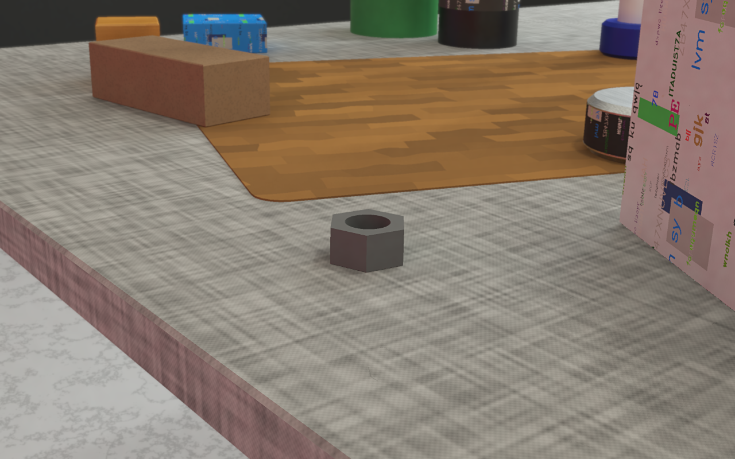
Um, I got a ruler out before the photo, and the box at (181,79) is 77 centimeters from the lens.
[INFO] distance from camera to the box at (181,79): 77 centimeters
